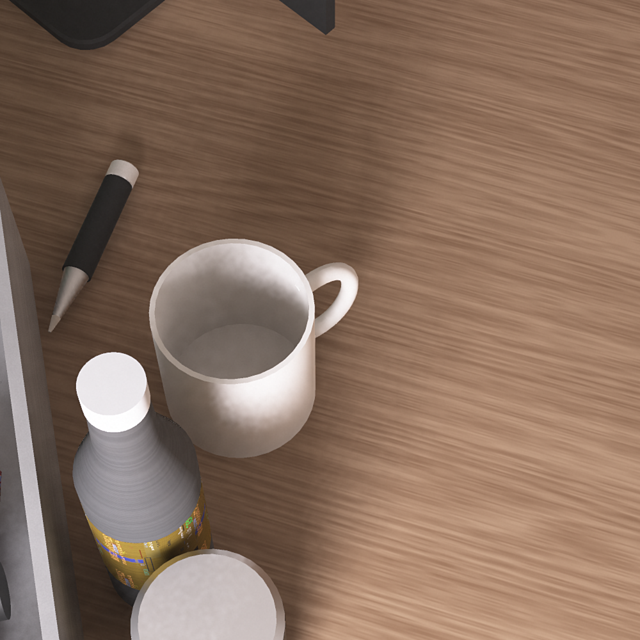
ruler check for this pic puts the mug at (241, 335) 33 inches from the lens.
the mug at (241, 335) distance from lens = 33 inches
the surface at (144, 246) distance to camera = 34 inches
